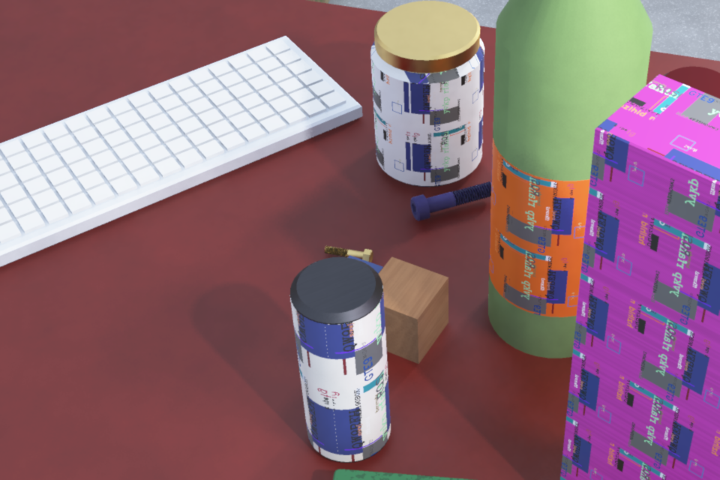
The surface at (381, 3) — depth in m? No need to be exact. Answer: Estimated at 2.66 m.
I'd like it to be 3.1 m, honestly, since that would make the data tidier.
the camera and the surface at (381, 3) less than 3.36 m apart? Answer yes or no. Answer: Yes.
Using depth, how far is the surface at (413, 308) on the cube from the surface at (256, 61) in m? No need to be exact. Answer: It comes to 0.36 m.
